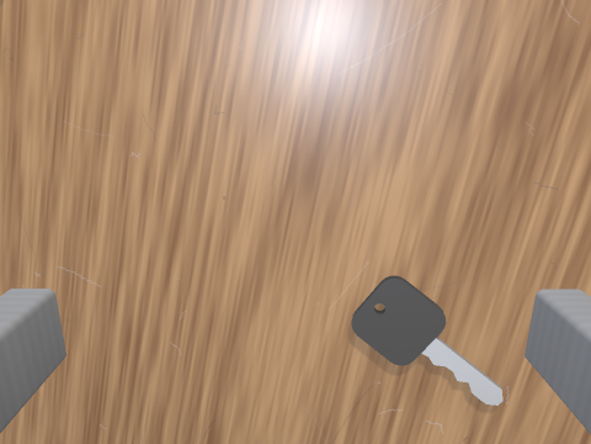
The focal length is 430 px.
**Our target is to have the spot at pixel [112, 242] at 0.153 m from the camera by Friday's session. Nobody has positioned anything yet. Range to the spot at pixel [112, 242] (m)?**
0.171

